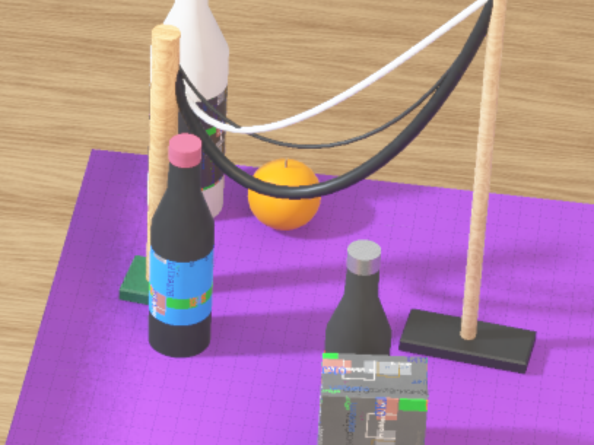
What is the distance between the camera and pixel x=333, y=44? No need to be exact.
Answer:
Approximately 5.3 metres.
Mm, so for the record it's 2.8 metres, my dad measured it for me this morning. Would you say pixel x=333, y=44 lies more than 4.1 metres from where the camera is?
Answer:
No.
